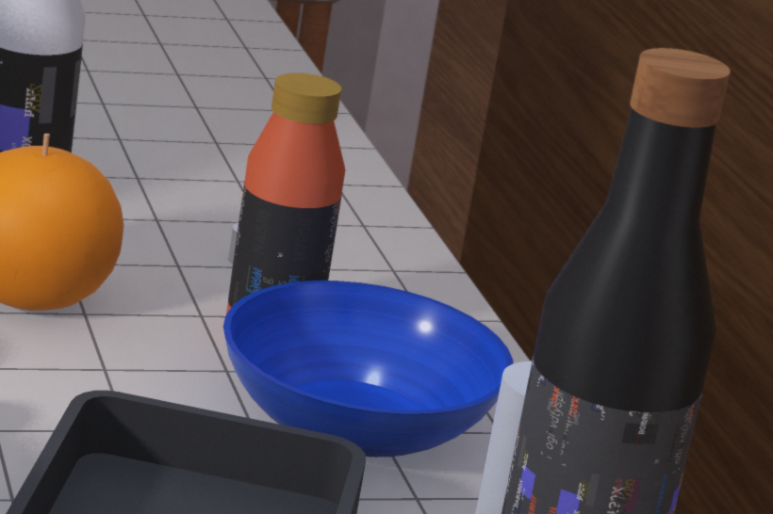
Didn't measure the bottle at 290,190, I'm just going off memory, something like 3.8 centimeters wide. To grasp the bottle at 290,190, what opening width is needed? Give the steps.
Distance ≈ 101.1 cm
Edge pixels: (243, 190), (340, 204)
Size in the image = sqrt((340 - 243)^2 + (204 - 190)^2) = 98 px
Focal length ≈ 2240 px
Real size = distance * size in the image / focal length = 101.1 * 98 / 2240 = 4.4 cm
